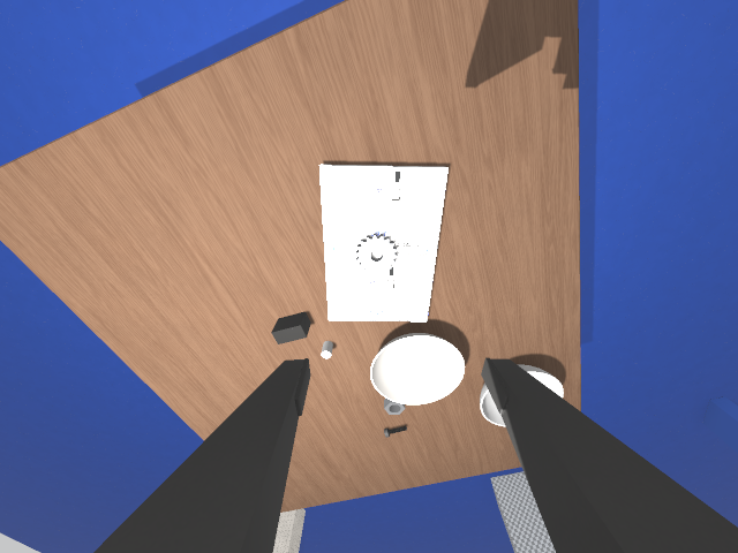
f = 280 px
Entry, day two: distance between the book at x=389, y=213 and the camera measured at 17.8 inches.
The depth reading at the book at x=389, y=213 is 17.8 inches.
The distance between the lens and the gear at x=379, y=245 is 18.3 inches.
